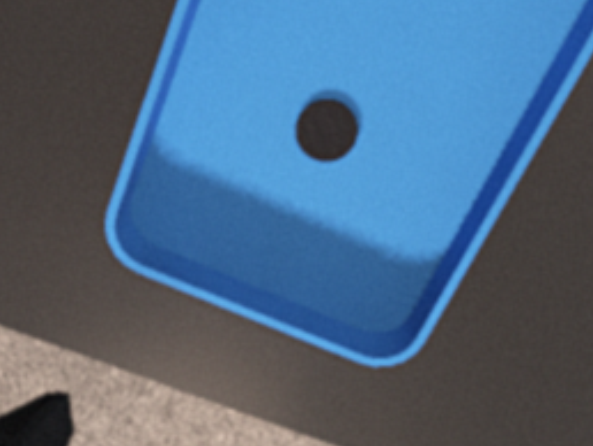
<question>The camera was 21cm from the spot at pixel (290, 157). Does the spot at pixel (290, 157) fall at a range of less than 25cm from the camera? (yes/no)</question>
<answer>Yes.</answer>
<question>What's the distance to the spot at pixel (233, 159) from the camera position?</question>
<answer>21cm.</answer>
